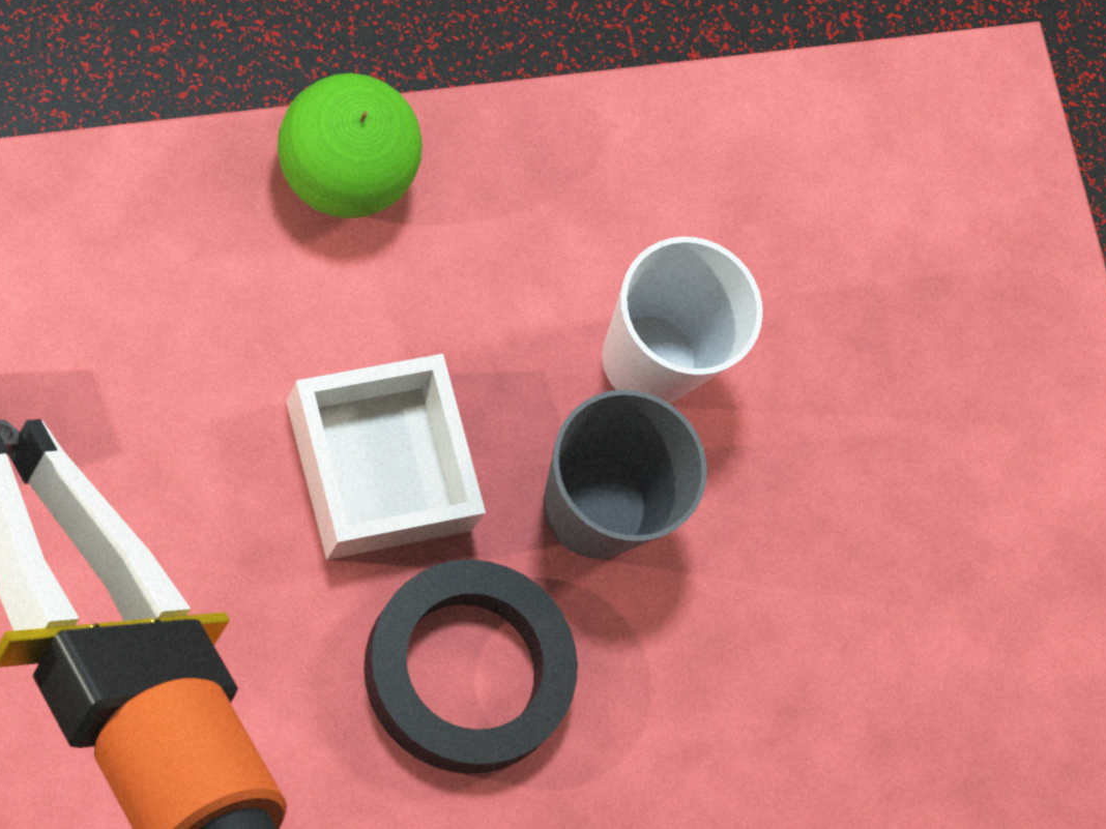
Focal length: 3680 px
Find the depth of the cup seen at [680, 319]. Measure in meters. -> 2.1 m
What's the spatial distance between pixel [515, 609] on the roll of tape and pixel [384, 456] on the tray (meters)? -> 0.11 m
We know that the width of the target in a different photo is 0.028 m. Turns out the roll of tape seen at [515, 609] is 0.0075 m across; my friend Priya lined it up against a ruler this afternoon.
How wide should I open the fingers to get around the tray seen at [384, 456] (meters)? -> 0.09 m
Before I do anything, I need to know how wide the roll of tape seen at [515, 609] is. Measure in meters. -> Roughly 0.12 m. The 0.0075 m figure must have the wrong number or unit.
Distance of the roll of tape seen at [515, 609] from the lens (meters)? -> 2.01 m
